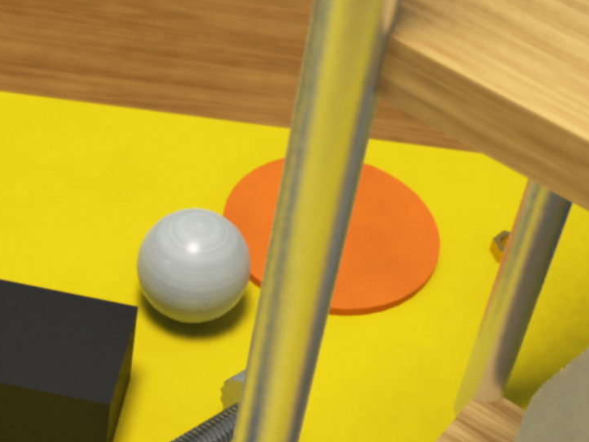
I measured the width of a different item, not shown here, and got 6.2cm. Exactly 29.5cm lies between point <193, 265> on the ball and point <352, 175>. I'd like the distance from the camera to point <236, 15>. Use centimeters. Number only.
215

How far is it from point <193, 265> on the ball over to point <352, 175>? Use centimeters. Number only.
29.5

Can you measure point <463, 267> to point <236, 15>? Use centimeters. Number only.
145.3

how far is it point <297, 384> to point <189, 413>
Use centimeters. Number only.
24.5

